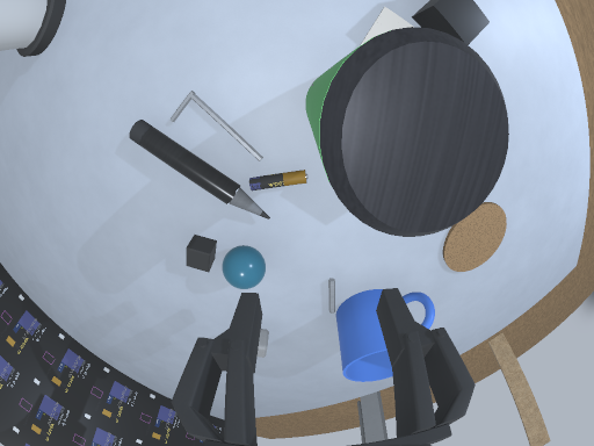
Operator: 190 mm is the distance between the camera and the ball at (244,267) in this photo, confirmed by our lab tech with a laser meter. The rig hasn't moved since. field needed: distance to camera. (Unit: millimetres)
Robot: 190 millimetres
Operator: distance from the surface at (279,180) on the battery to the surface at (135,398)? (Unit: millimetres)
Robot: ~749 millimetres
